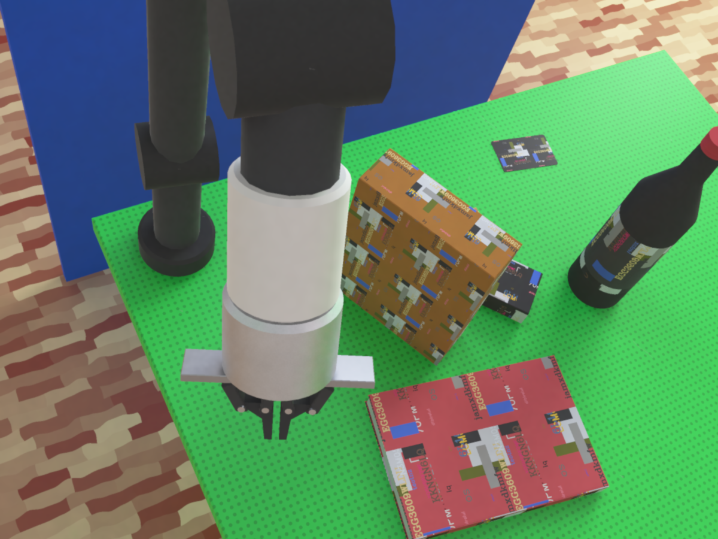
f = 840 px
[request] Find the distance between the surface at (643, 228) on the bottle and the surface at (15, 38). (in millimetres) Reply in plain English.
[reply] In the real scene, the surface at (643, 228) on the bottle and the surface at (15, 38) are separated by 829mm, point to point.
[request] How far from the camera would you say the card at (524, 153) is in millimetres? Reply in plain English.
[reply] Along the camera's viewing axis, the card at (524, 153) is 1177mm out.
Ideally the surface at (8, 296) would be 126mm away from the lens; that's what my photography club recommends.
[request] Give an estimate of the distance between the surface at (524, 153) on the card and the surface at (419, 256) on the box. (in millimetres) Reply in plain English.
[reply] Between the surface at (524, 153) on the card and the surface at (419, 256) on the box, the distance is 392mm.
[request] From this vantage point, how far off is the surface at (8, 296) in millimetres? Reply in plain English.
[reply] Along the camera's viewing axis, the surface at (8, 296) is 1627mm out.
